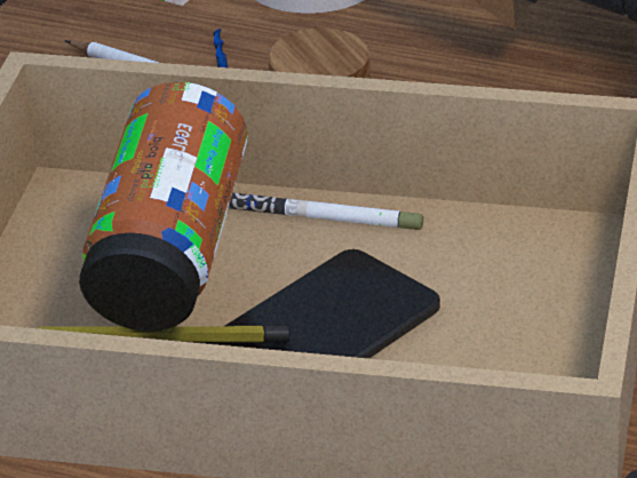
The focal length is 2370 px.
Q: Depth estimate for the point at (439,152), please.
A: 1.36 meters
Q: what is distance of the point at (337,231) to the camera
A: 1.35 meters
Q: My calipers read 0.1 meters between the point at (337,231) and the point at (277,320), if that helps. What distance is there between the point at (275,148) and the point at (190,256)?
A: 0.19 meters
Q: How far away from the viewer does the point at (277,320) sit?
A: 1.32 meters
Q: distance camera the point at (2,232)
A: 1.41 meters
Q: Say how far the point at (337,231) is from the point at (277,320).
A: 0.1 meters
